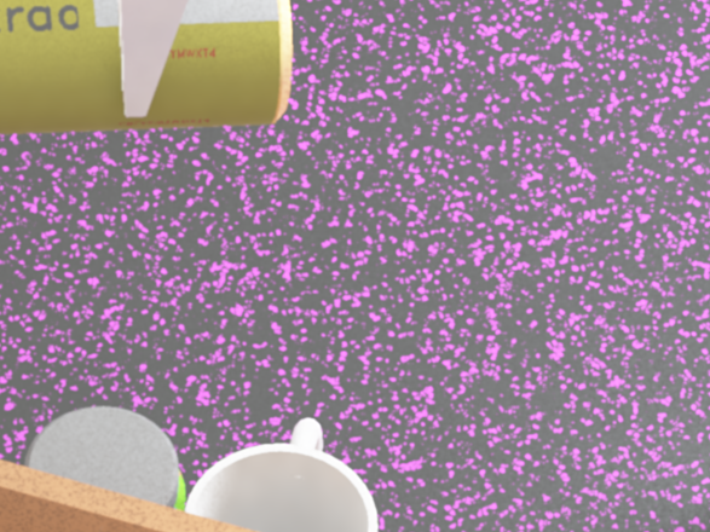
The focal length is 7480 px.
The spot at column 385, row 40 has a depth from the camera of 3.2 m.
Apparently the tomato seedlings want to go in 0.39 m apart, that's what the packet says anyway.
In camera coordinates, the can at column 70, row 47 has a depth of 2.82 m.
